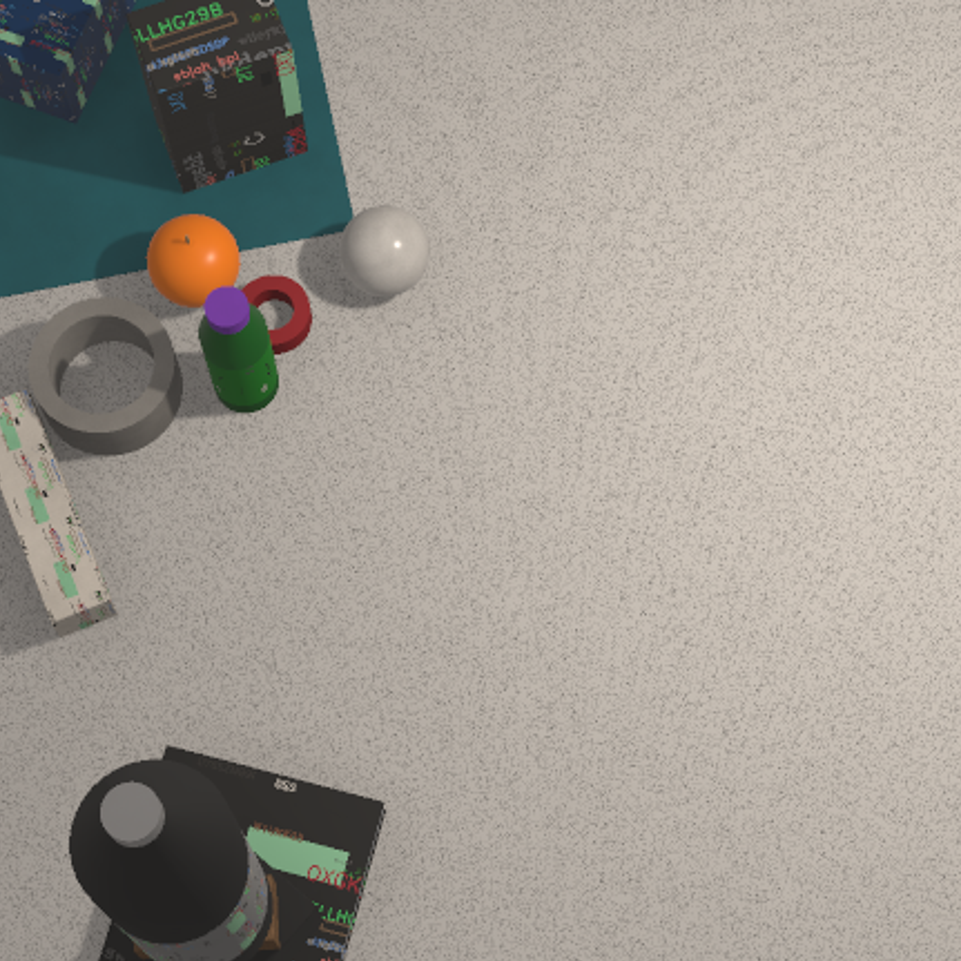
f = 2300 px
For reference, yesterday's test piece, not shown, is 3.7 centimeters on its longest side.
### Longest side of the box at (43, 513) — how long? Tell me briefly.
The true length of the box at (43, 513), not its pixel size, is 17.7 centimeters.

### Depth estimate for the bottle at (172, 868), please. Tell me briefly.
The distance between the lens and the bottle at (172, 868) is 118 centimeters.

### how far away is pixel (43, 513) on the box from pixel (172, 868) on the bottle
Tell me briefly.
Pixel (172, 868) on the bottle and pixel (43, 513) on the box are 49.7 centimeters apart.

